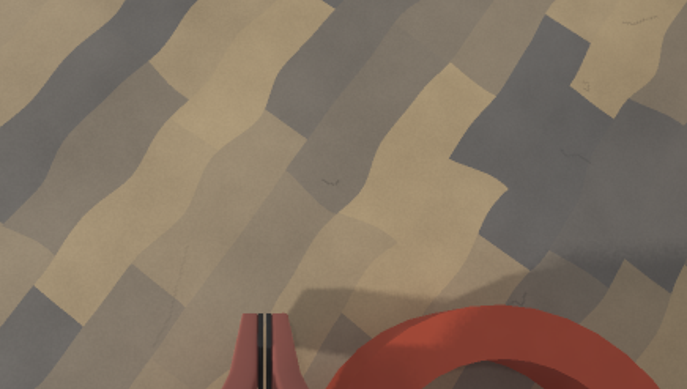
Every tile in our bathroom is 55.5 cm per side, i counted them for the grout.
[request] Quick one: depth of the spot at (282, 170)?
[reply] 16.8 cm
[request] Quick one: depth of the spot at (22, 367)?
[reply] 13.3 cm
